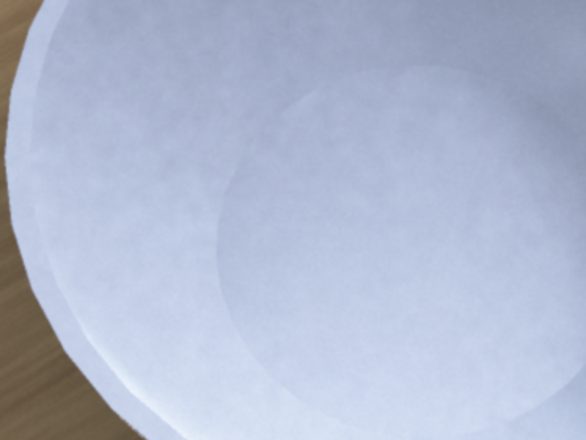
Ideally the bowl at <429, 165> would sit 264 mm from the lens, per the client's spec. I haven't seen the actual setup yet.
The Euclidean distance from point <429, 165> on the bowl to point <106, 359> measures 62 mm.
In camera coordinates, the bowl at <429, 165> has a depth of 348 mm.
